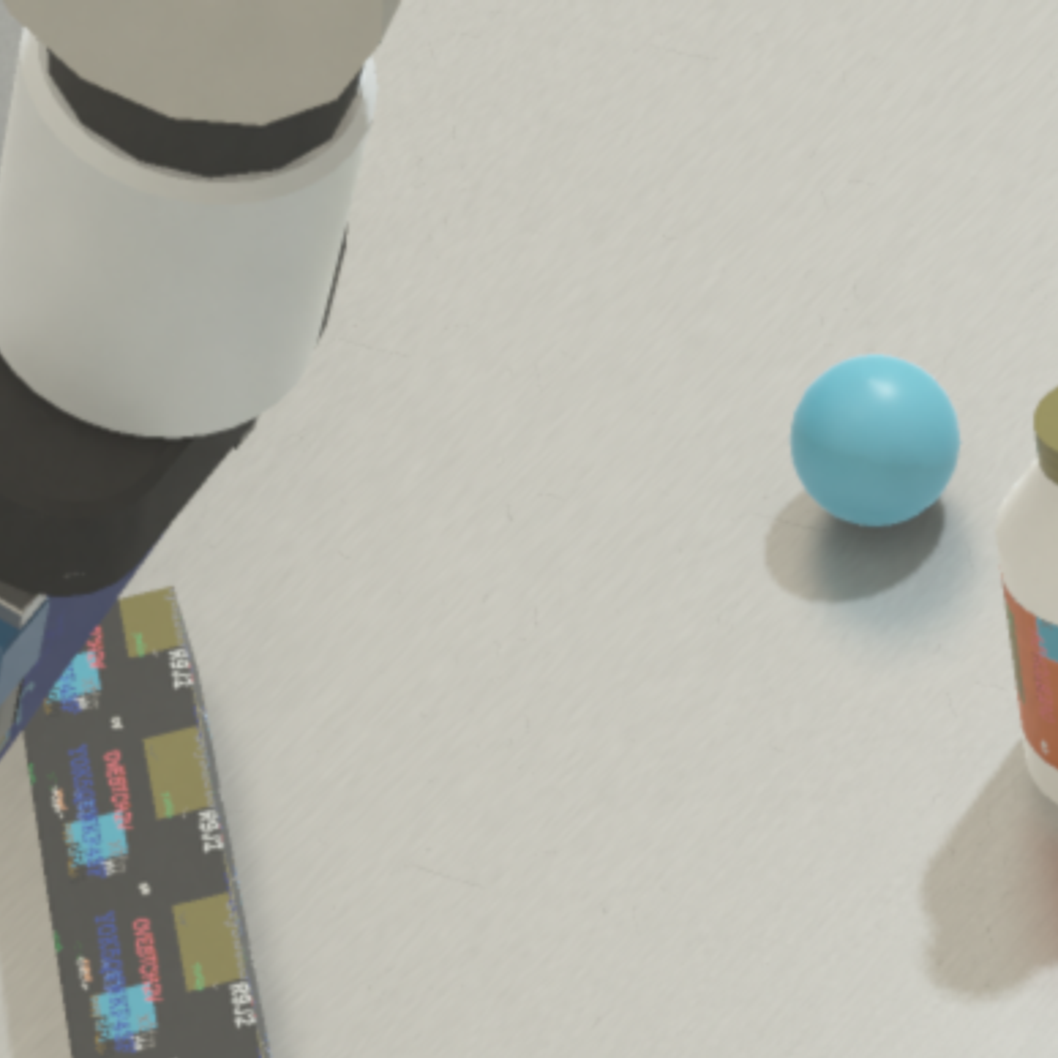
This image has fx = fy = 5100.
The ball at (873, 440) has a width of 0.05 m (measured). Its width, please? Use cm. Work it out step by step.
Real size = 5.0 cm (your figure)
No estimate is needed, so the answer is 5.0 cm.
